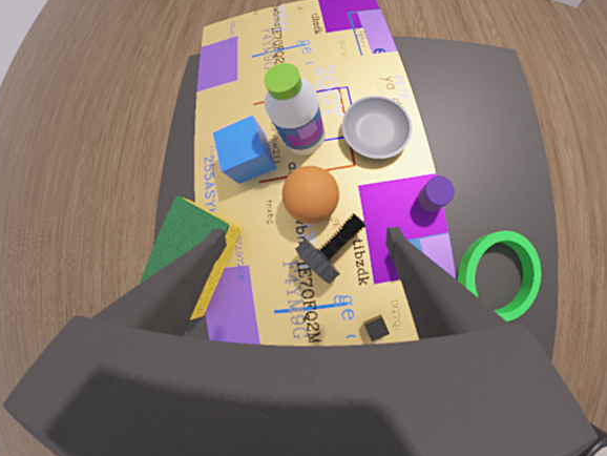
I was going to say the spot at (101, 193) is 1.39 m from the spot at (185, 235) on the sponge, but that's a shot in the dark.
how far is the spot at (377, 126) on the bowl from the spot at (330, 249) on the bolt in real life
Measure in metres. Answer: 0.15
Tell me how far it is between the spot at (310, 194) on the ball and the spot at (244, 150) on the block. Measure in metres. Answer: 0.08
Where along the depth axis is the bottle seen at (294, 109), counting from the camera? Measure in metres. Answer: 0.23
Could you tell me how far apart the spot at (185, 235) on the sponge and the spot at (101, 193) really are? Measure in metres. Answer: 1.41
